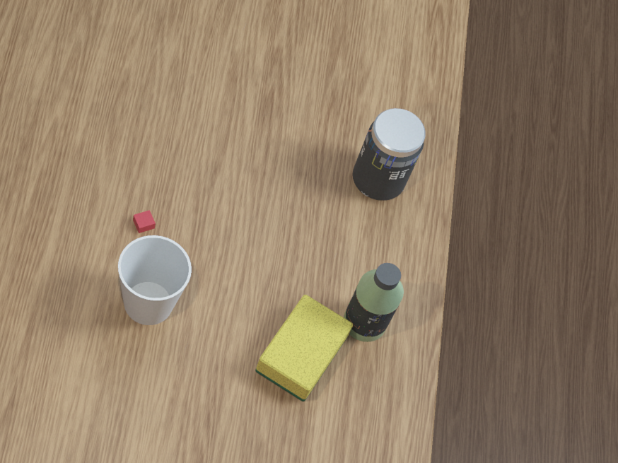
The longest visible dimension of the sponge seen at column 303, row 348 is 12 centimeters.
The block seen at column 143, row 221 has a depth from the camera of 180 centimeters.
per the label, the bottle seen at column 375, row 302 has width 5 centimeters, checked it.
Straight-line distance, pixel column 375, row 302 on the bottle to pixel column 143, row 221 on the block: 30 centimeters.
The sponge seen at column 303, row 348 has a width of 7 centimeters.
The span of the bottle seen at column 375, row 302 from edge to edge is 5 centimeters.
